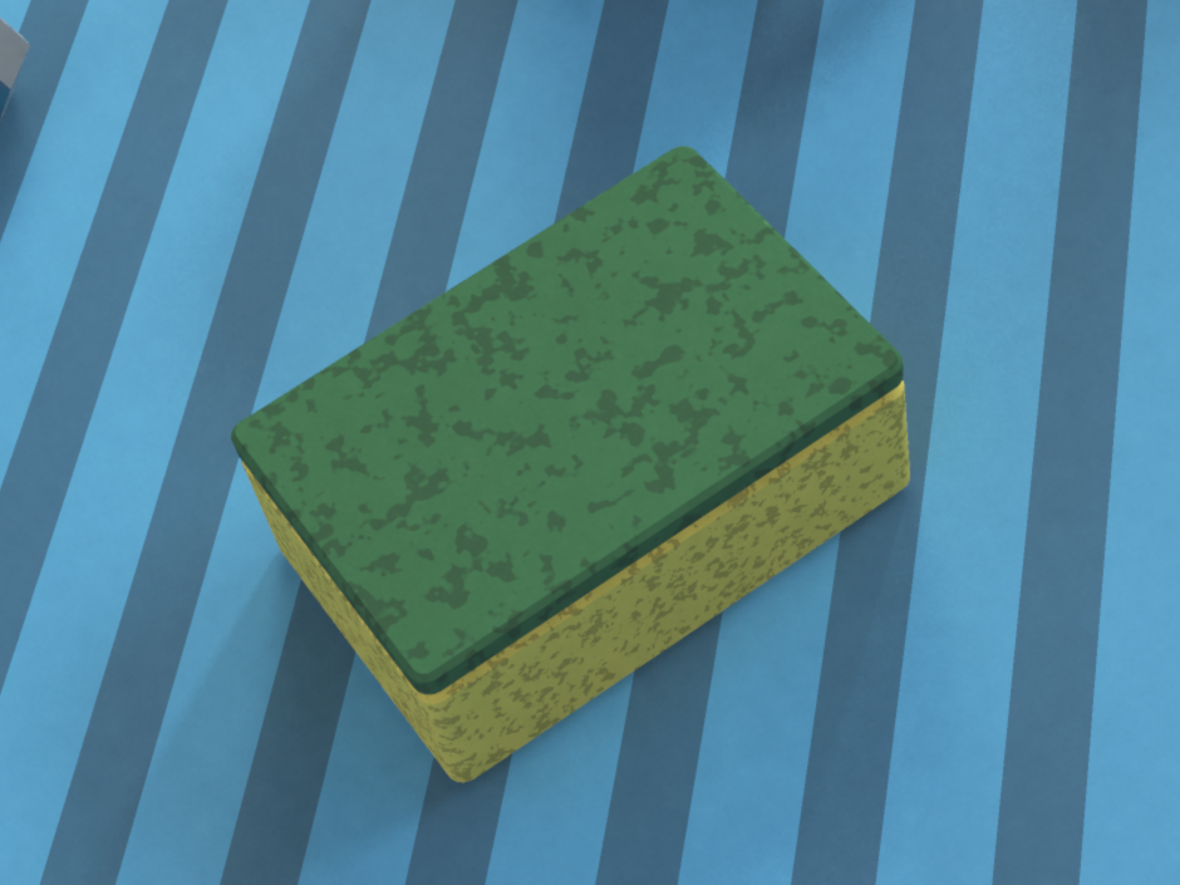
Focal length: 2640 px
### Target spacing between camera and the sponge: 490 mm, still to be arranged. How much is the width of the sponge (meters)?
0.07

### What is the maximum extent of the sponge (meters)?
0.099

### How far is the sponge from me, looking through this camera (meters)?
0.423

